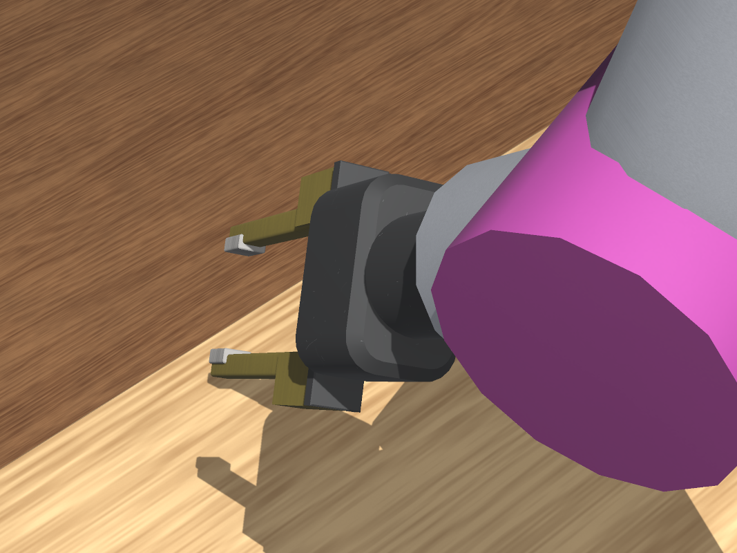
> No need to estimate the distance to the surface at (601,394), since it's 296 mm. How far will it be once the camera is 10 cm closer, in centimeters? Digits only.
19.6
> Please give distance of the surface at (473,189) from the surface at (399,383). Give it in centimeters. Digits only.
46.9
